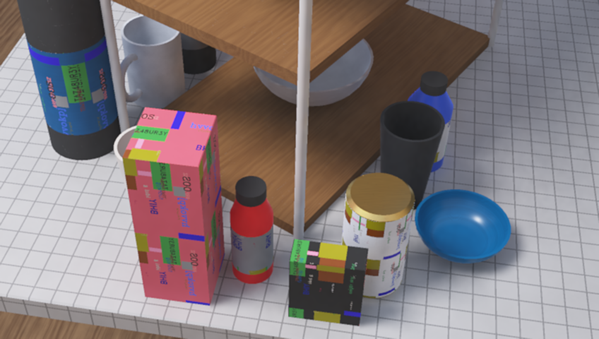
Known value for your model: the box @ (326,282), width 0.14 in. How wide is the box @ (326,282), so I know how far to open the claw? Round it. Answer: About 3 in, going by the photo. Is 0.14 in a typo?
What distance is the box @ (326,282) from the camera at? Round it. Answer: 31 in
